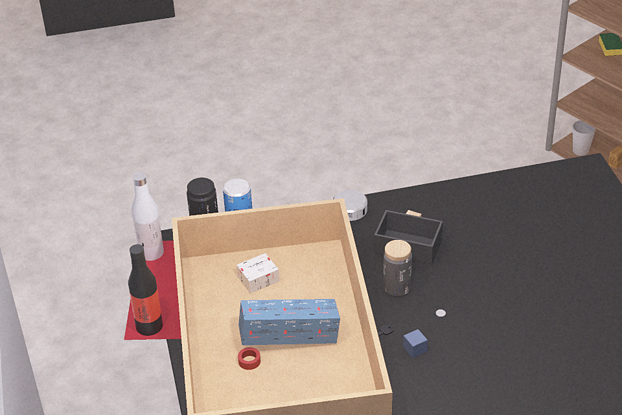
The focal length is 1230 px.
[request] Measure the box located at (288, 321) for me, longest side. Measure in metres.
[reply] ~0.22m
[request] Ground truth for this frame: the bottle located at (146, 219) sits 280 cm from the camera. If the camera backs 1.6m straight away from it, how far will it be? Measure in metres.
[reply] 4.4m
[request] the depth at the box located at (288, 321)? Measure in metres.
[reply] ~2.59m
